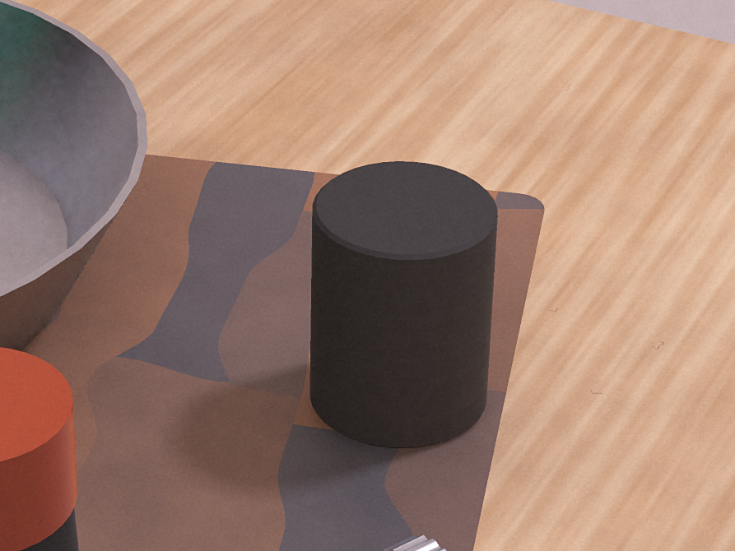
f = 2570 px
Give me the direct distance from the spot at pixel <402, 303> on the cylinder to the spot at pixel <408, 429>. about 4.4cm
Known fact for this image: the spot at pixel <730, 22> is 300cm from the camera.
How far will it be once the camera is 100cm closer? 200cm
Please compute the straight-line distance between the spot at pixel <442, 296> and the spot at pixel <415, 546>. about 8.4cm
